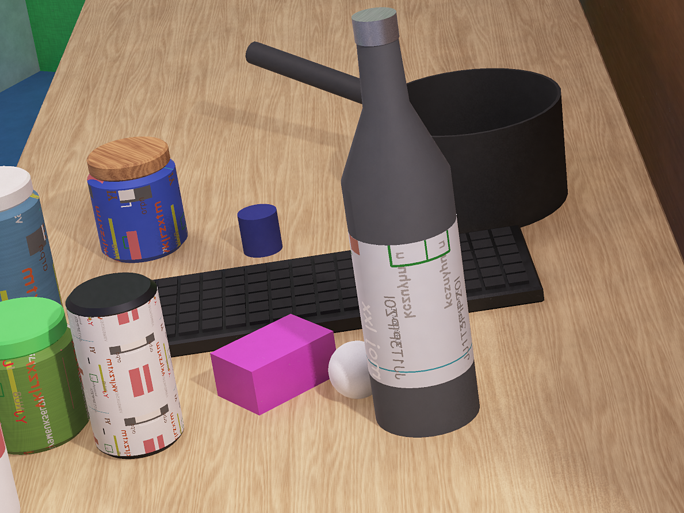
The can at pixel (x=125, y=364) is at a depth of 1.36m.
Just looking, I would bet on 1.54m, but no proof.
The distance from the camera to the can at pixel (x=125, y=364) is 1.36m.
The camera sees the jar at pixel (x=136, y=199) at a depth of 1.69m.
